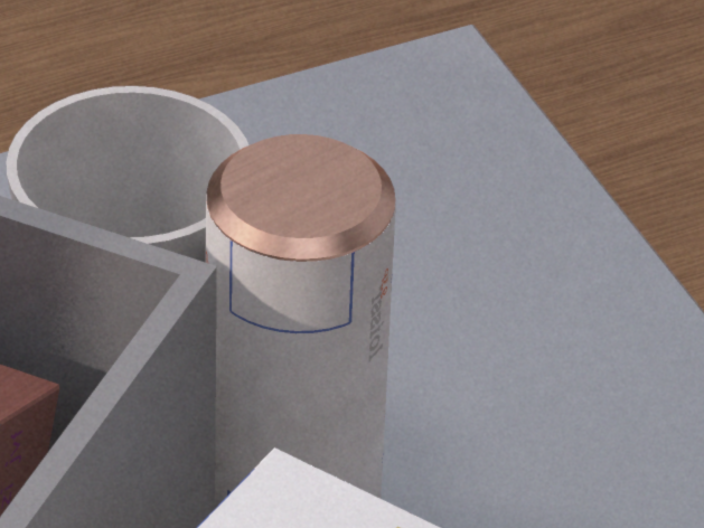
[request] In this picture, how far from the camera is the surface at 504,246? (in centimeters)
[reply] 122.7 cm
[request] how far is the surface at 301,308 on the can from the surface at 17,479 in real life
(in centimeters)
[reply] 9.3 cm
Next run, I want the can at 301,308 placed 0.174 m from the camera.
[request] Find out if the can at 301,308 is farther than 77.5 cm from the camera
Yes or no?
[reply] yes
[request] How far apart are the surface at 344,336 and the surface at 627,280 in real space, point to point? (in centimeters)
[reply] 19.4 cm
